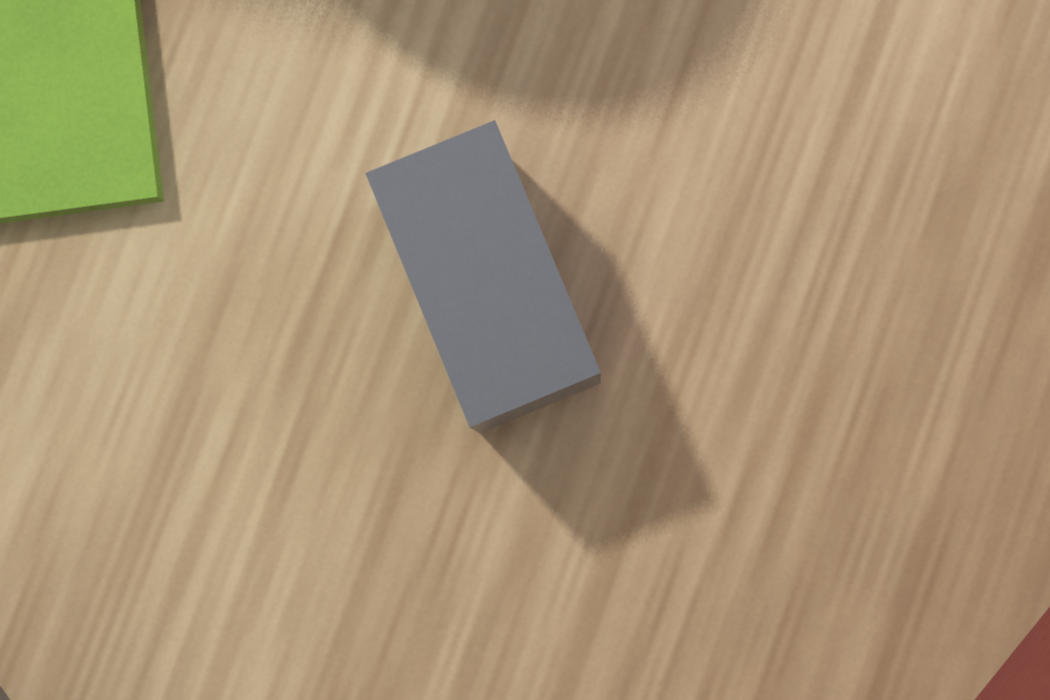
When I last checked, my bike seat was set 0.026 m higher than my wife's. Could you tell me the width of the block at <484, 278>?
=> approx. 0.021 m
